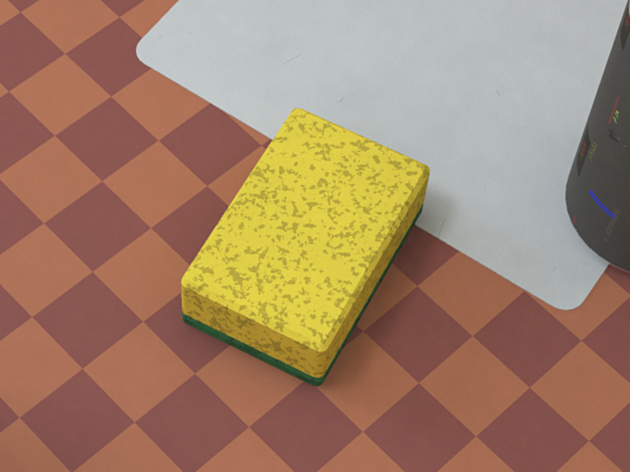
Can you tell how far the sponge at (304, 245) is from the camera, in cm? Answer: ~58.3cm.
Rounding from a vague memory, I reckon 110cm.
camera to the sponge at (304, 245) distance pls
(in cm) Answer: ~58.3cm.
